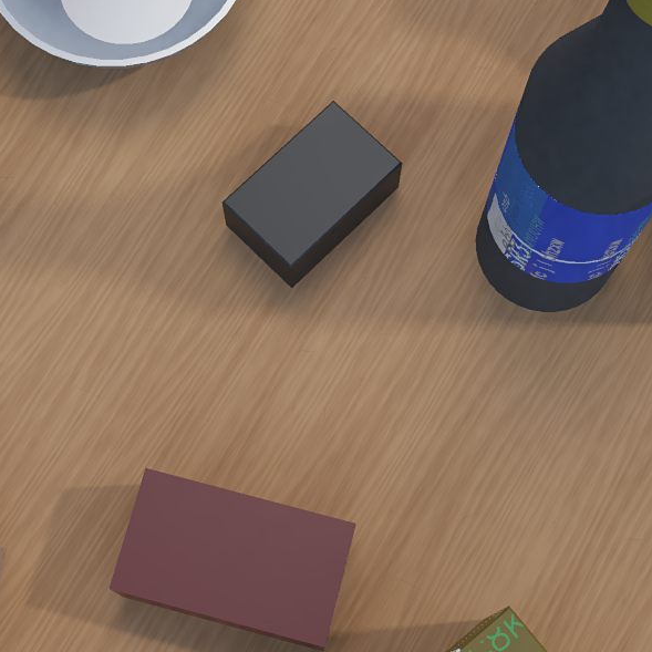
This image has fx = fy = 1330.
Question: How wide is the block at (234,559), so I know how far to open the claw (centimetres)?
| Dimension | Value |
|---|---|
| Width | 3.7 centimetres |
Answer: 3.7

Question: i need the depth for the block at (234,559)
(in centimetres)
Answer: 38.4

